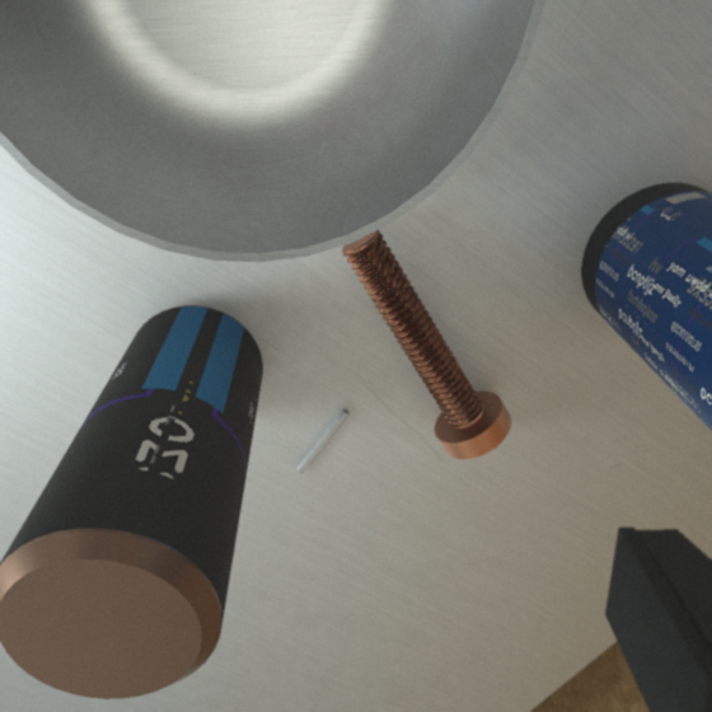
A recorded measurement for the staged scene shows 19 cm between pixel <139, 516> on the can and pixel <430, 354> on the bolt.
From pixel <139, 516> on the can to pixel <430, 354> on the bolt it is 19 cm.
